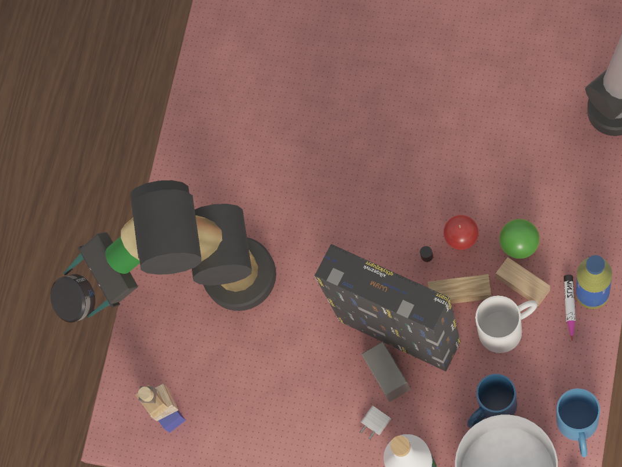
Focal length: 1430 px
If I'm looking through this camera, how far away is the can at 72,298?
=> About 2.58 meters
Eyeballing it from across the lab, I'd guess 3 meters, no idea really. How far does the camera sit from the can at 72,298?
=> About 2.58 meters
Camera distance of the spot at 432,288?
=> About 2.55 meters
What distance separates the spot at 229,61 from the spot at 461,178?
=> About 0.52 meters
